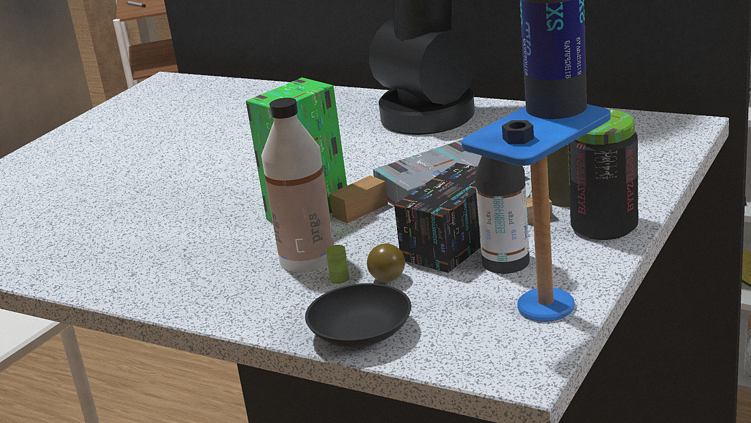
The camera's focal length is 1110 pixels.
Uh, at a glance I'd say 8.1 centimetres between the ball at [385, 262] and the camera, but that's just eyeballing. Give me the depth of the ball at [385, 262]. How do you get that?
Real size ≈ 4.1 cm
Edge pixels: (367, 263), (404, 263)
Size in the image = 404 − 367 = 37 px
Distance from the camera = focal length × real size / size in the image = 1110 × 4.1 / 37 = 123.0 cm
